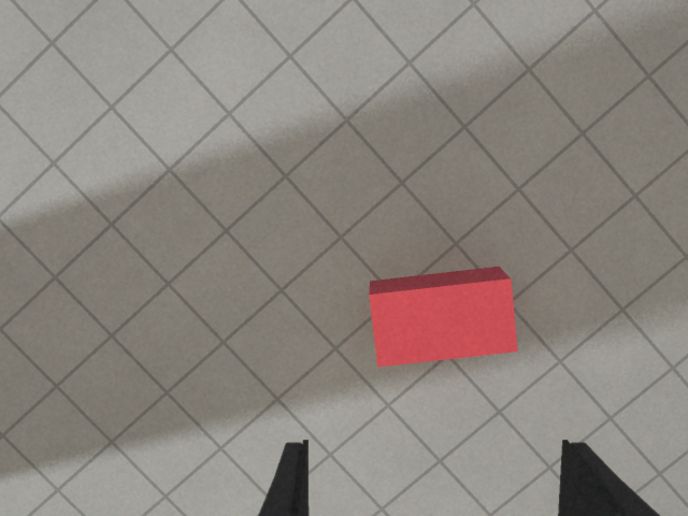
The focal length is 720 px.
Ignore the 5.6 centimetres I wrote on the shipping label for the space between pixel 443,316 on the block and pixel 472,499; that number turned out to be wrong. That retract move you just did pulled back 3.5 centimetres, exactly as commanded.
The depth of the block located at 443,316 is 22.8 centimetres.
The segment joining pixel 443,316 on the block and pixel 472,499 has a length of 7.9 centimetres.
